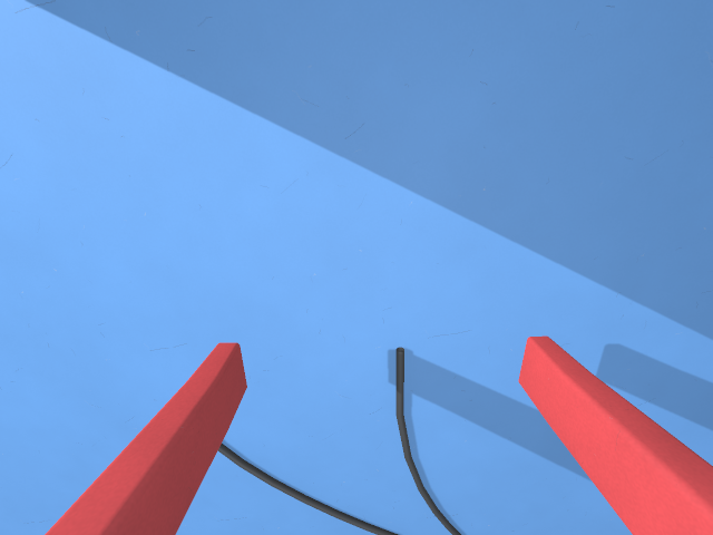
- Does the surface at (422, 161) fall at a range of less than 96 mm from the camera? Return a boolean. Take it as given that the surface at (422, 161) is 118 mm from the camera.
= False.
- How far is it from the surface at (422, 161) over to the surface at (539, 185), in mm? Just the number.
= 46
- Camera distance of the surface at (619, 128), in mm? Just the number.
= 112
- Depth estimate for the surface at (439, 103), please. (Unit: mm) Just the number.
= 110
